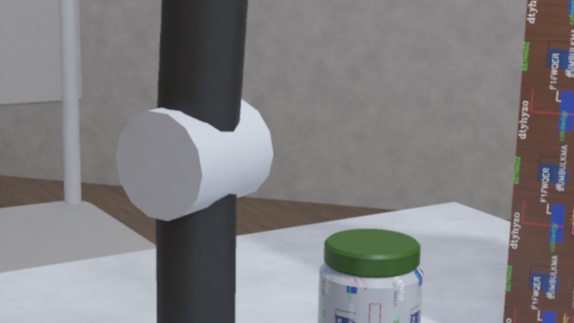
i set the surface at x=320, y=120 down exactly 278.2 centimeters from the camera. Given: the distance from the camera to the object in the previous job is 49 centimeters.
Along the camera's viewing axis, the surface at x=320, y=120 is 278.2 centimeters out.
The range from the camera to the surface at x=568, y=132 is 56.4 centimeters.
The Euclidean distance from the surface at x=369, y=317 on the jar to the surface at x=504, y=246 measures 30.6 centimeters.
